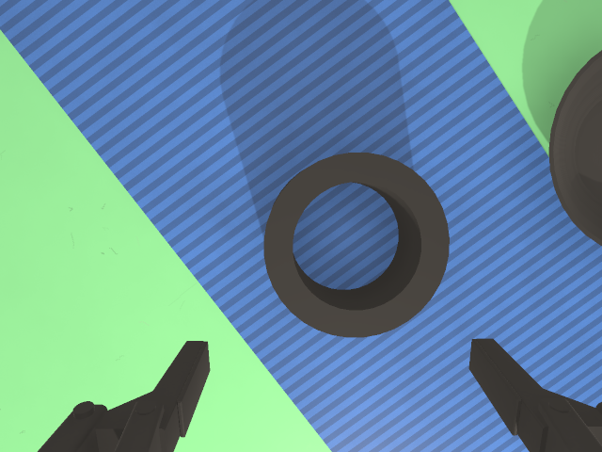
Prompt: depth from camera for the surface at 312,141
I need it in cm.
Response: Estimated at 28.3 cm.

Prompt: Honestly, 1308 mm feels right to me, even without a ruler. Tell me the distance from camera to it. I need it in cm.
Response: It's 28.3 cm away.

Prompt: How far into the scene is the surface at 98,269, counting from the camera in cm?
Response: It's about 28.5 cm away.

